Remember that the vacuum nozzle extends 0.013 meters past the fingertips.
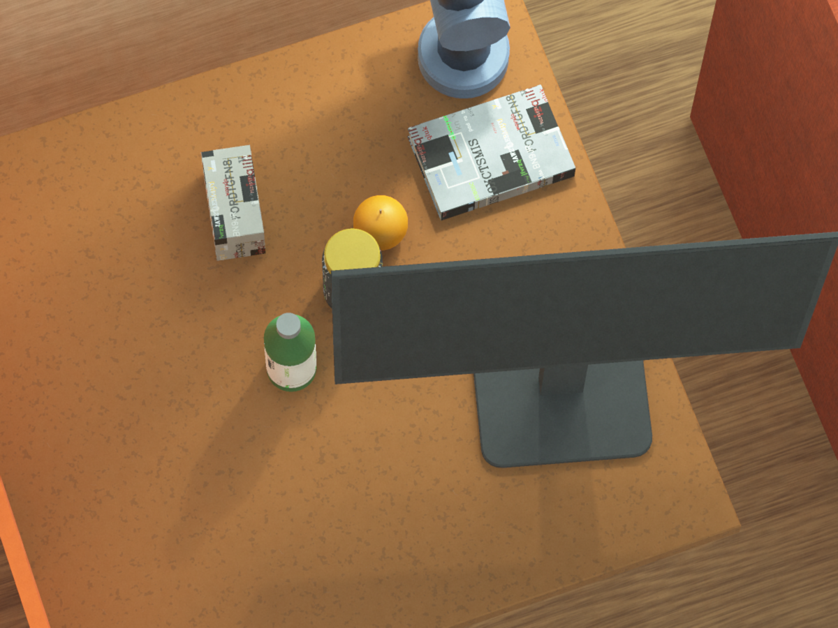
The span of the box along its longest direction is 0.14 meters.
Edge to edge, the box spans 0.06 meters.
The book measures 0.13 meters across.
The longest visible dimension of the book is 0.19 meters.
